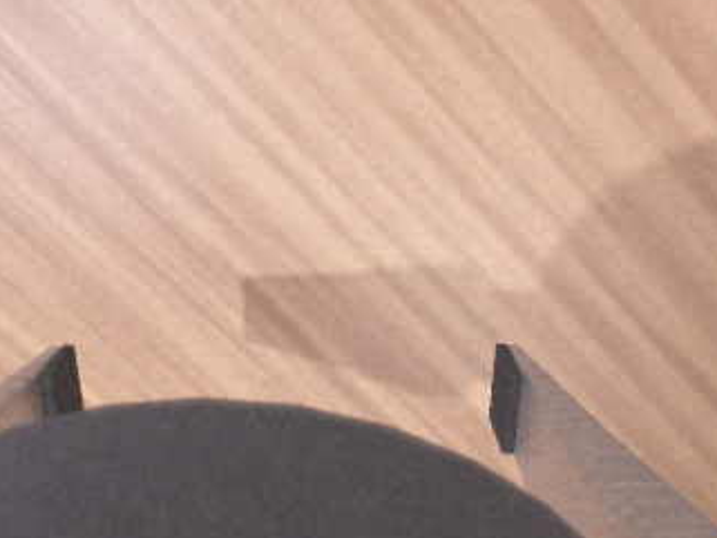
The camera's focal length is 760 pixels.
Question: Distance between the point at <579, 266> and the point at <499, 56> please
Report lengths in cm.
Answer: 5 centimetres.

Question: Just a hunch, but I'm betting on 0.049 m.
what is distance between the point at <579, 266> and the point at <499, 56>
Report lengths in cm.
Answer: 5 centimetres.

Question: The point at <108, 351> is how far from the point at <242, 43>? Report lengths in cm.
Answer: 8.5 centimetres.

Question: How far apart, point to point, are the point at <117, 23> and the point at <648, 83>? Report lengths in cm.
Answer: 11.4 centimetres.

